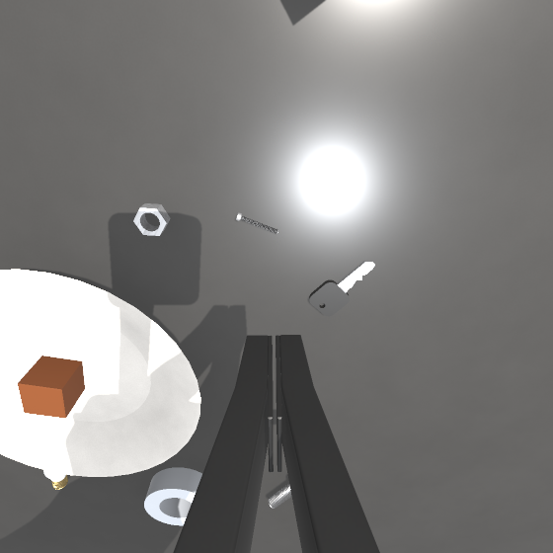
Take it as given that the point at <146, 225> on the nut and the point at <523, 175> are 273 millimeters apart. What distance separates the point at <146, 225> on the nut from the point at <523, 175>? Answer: 273 millimeters
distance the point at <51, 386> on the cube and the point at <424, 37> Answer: ~373 millimeters
